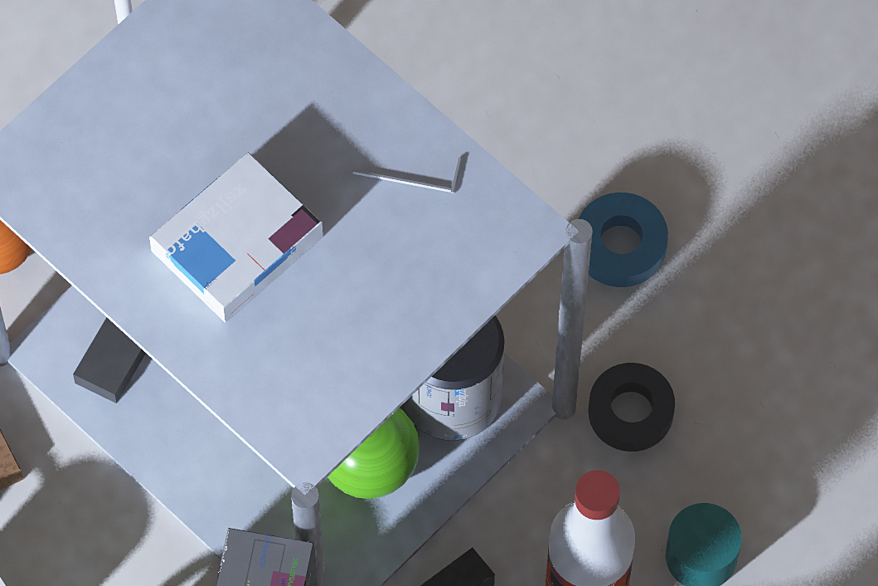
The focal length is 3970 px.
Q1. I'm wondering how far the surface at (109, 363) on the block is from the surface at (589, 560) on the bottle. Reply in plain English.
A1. The vector from the surface at (589, 560) on the bottle to the surface at (109, 363) on the block has a length of 42 cm.

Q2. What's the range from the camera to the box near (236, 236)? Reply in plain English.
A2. The box near (236, 236) sits 264 cm from the camera.

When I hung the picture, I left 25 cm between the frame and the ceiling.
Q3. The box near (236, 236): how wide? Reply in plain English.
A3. For the box near (236, 236), the width is 9 cm.

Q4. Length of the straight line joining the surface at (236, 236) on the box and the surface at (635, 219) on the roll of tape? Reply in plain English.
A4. A string stretched from the surface at (236, 236) on the box to the surface at (635, 219) on the roll of tape would measure 46 cm.

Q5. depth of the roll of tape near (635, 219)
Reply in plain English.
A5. The camera is separated from the roll of tape near (635, 219) by 300 cm.

